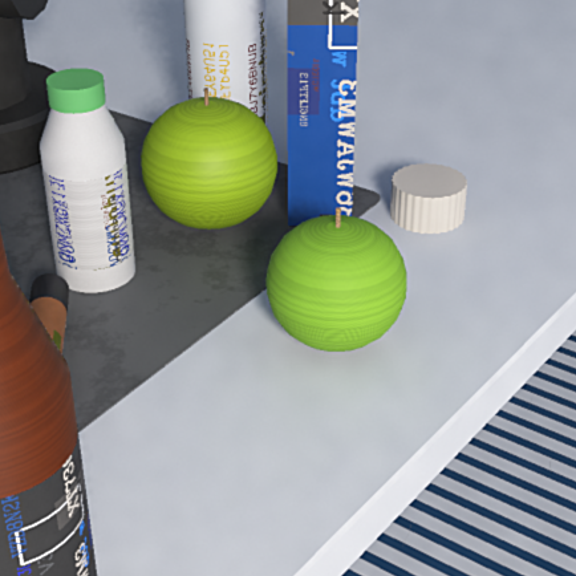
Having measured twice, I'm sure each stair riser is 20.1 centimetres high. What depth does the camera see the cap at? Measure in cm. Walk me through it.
Real span: about 4.5 cm
Edge pixels: (390, 198), (465, 198)
Span in pixels = 465 - 390 = 75 px
Focal length: about 1200 px
Depth = focal length * real span / span in pixels = 1200 * 4.5 / 75 = 72.0 cm
